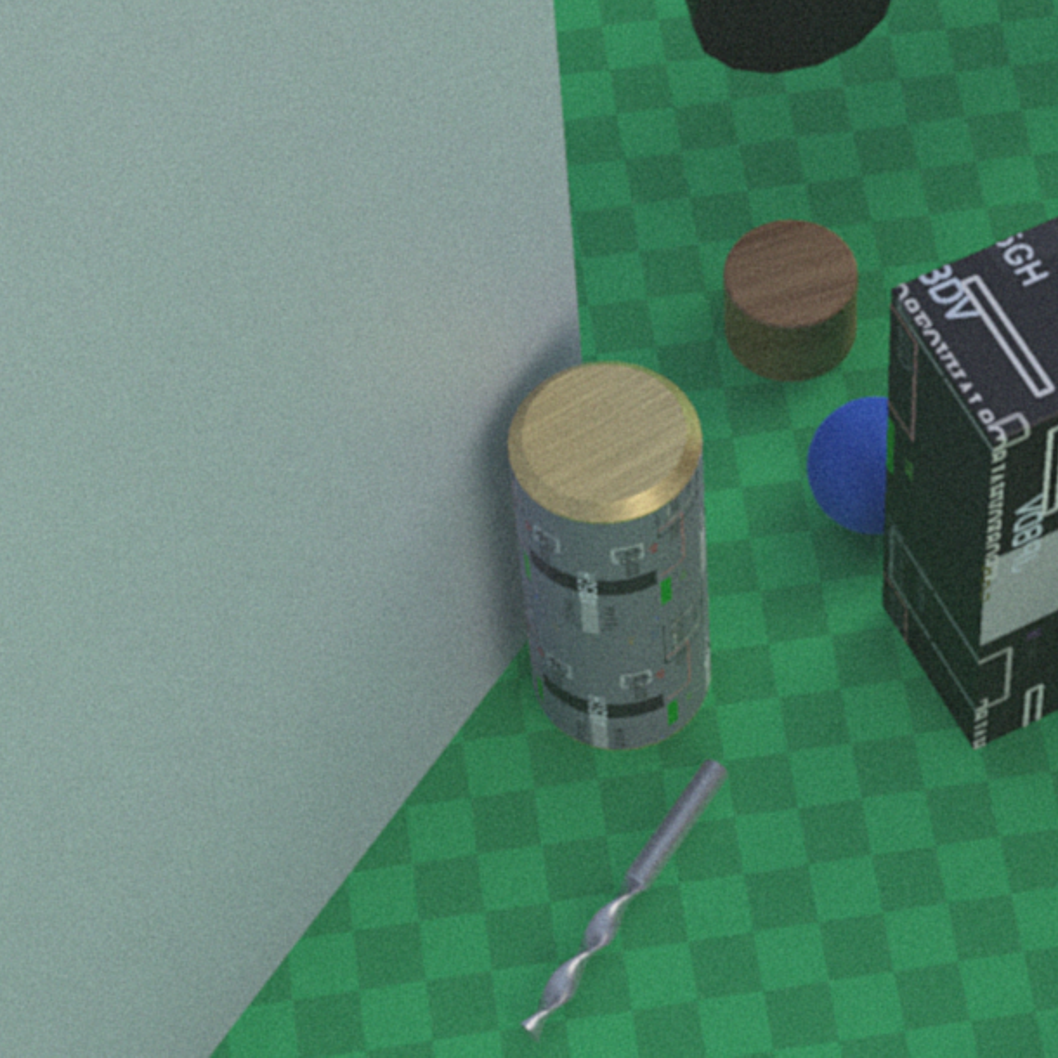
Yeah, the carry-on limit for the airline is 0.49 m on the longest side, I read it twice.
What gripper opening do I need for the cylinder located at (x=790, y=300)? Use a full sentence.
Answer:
In reality, the cylinder located at (x=790, y=300) is 0.04 m wide.
